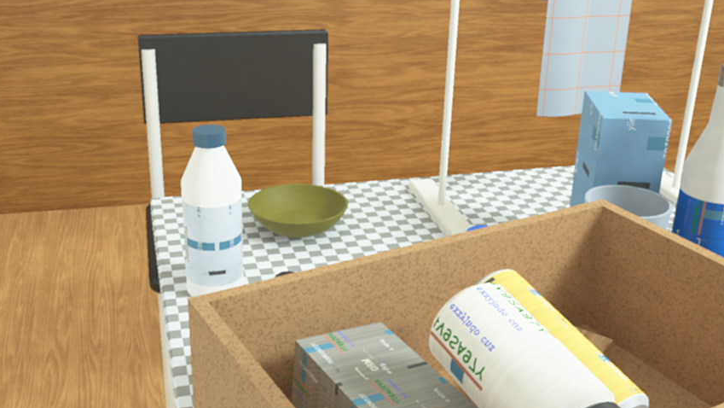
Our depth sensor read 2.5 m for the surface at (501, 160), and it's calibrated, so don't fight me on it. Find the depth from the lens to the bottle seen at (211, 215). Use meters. The depth is 0.574 m.
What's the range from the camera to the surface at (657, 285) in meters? 0.523 m.
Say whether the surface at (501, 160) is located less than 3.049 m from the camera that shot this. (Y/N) Y.
